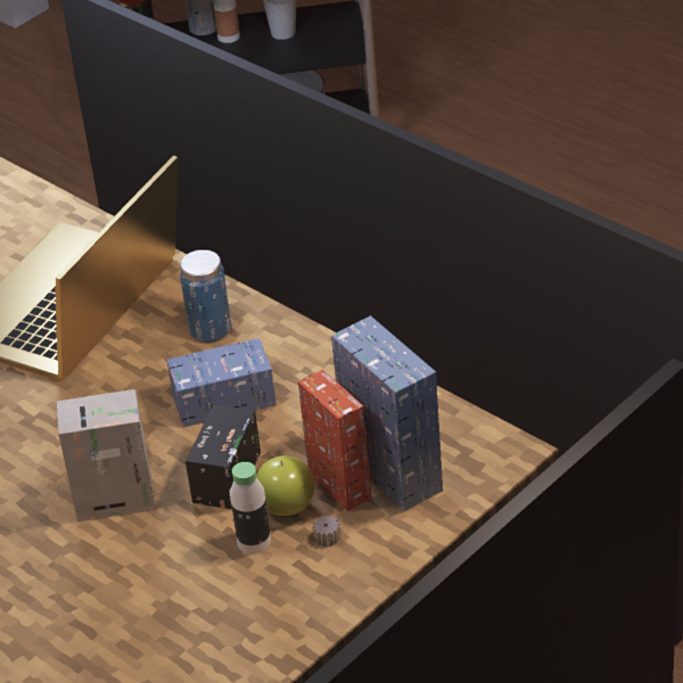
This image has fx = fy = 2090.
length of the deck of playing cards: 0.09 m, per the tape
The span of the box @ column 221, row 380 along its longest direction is 0.14 m.
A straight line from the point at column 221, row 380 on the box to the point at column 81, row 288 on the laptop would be 0.25 m long.
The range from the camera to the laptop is 2.97 m.
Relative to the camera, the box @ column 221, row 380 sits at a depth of 2.9 m.
